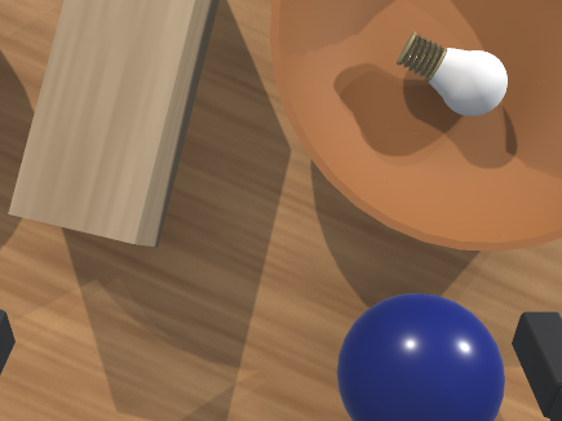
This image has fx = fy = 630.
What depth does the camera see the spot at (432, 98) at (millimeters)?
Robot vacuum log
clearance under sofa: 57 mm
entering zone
252 mm
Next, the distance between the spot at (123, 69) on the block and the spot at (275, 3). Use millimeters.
60 mm
